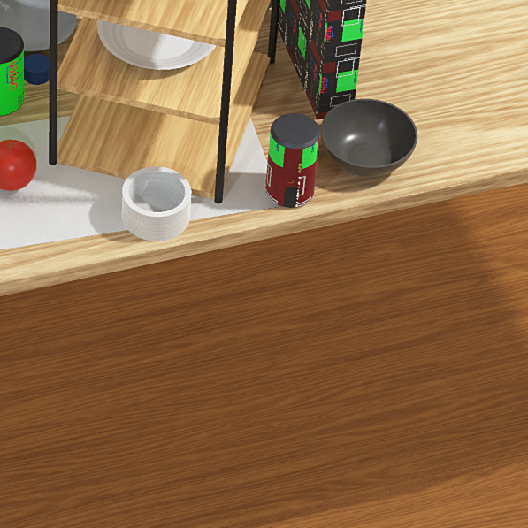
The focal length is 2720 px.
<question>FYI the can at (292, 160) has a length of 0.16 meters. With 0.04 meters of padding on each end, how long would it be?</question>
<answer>0.24 meters</answer>
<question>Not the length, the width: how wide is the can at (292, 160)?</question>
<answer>~0.08 meters</answer>
